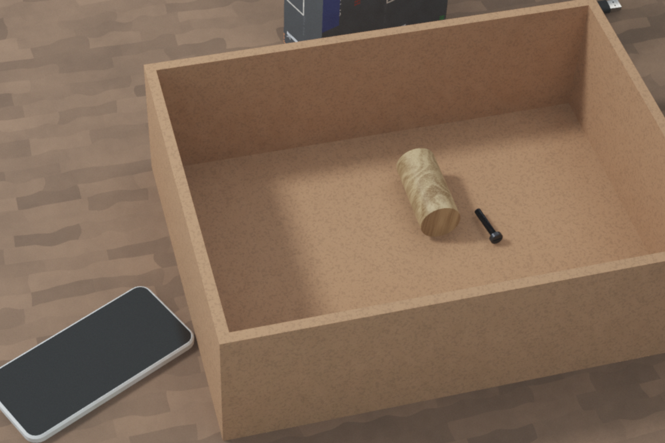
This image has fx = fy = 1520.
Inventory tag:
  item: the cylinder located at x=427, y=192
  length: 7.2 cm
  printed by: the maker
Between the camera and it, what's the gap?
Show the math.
Physical span ≈ 7.2 cm (from the question)
Edge pixels: (410, 151), (445, 234)
Span in the image = √((445 - 410)² + (234 - 151)²) = 90 px
Depth = focal length · physical span / span in the image = 1520 · 7.2 / 90 = 121.6 cm
